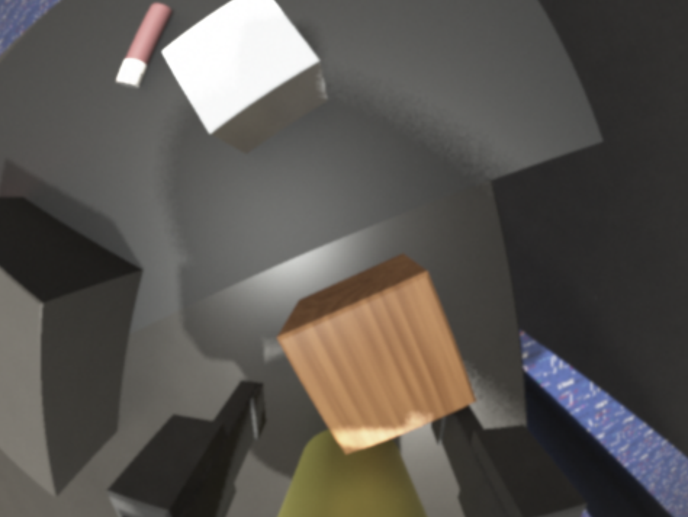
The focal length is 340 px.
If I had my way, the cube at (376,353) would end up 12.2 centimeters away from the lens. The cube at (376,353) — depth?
11.3 centimeters
